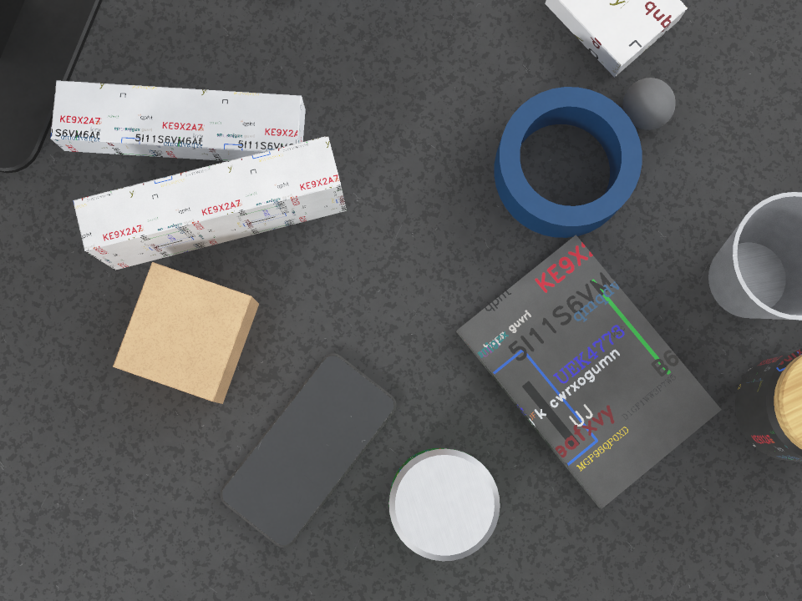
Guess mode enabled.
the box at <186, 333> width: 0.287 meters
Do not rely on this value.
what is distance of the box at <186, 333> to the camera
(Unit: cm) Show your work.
Real size ~ 8.4 cm
Edge pixels: (133, 314), (241, 352)
Apparent size = sqrt((241 - 133)**2 + (352 - 314)**2) = 114 px
Focal length ~ 1150 px
Depth = focal length * real size / apparent size = 1150 * 8.4 / 114 = 84.7 cm
